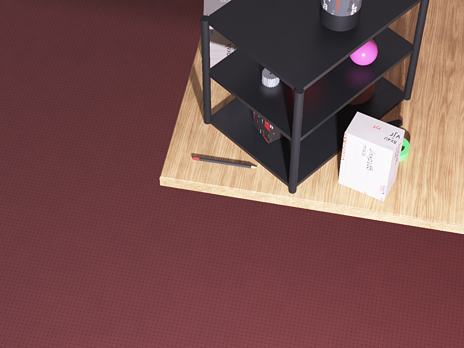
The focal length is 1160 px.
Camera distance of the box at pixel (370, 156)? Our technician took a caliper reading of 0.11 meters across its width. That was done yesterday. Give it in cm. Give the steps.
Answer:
True size ≈ 11.0 cm (from the question)
Endpoints: (343, 145), (397, 167)
Size in pixels = √((397 − 343)² + (167 − 145)²) = 58 px
Distance from the camera = focal length × true size ÷ size in pixels = 1160 × 11.0 ÷ 58 = 220.0 cm
